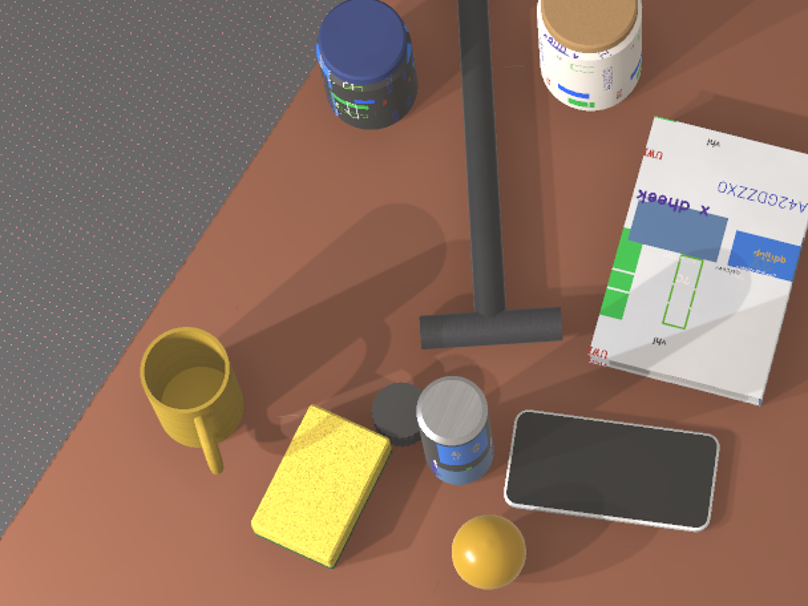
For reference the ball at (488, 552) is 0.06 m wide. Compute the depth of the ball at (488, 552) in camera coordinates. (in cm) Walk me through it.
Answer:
Actual size ≈ 6.0 cm (from the question)
Endpoints: (452, 551), (525, 551)
Apparent size = 525 − 452 = 73 px
Focal length ≈ 3580 px
Distance from the camera = focal length × actual size ÷ apparent size = 3580 × 6.0 ÷ 73 = 294.2 cm
